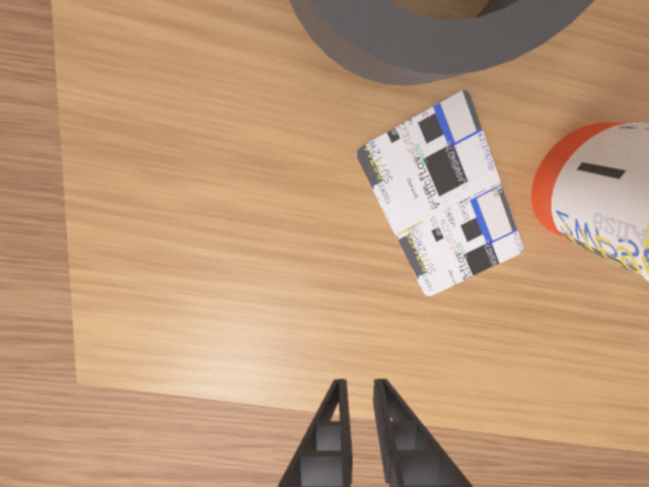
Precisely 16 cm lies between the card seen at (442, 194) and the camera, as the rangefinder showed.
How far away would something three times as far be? 48 cm
